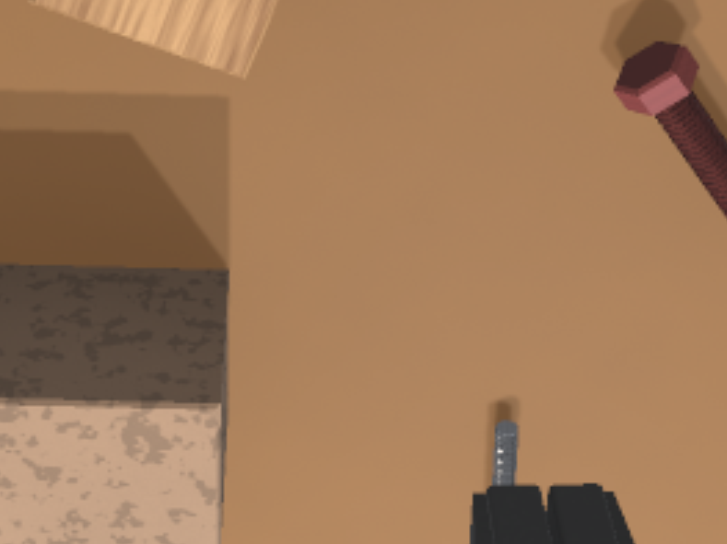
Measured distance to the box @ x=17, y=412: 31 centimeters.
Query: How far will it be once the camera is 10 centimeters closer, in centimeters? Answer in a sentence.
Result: That comes to 21 centimeters.
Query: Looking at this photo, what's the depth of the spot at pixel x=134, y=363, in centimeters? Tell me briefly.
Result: 32.1 centimeters.
